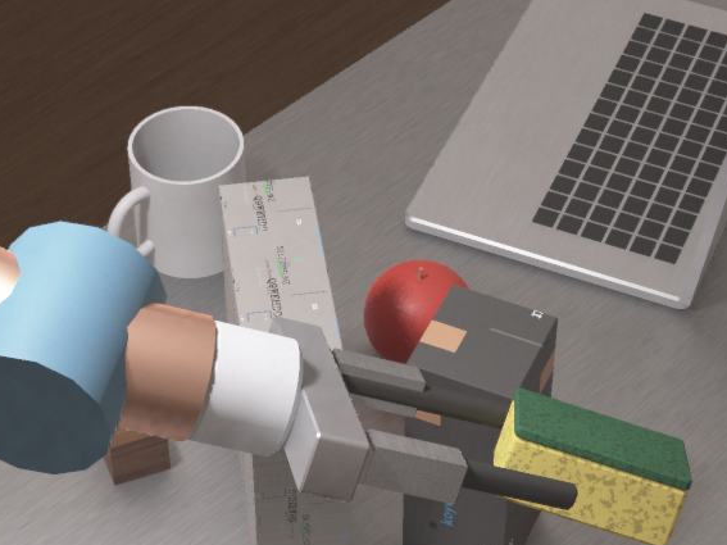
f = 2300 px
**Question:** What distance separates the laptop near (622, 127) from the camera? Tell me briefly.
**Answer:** I'd estimate 176.6 cm.

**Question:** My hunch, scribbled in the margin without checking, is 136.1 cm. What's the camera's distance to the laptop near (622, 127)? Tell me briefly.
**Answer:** I'd say 176.6 cm.

